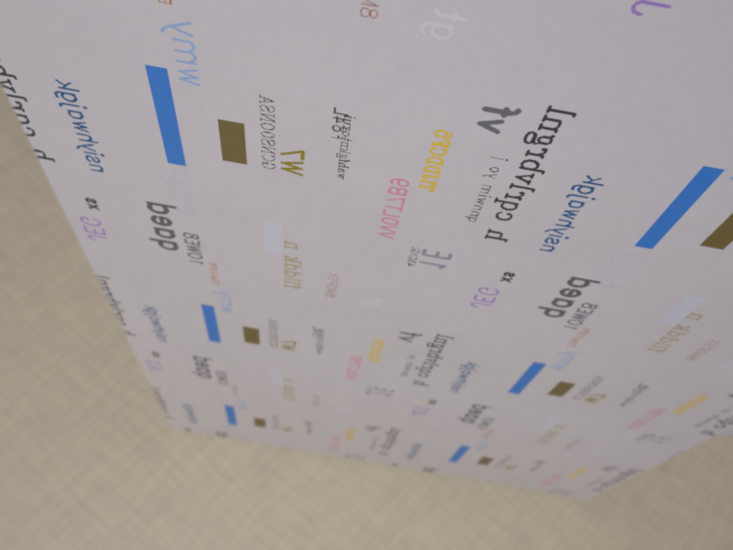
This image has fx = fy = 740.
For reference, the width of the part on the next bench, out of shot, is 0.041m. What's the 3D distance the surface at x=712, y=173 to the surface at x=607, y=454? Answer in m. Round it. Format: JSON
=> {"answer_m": 0.18}
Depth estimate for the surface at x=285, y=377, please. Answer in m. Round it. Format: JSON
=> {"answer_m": 0.25}
